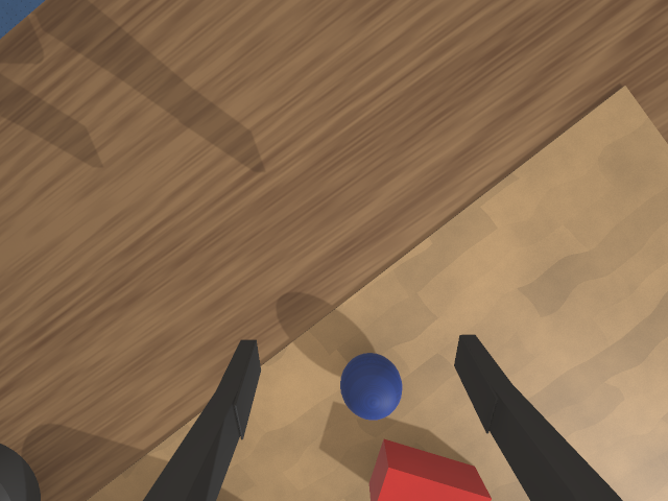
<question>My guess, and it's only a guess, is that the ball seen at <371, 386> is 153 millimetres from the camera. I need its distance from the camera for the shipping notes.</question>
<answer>184 millimetres</answer>
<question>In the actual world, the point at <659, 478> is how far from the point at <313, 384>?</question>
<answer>253 millimetres</answer>
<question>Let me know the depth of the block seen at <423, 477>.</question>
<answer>200 millimetres</answer>
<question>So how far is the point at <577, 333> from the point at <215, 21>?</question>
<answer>322 millimetres</answer>
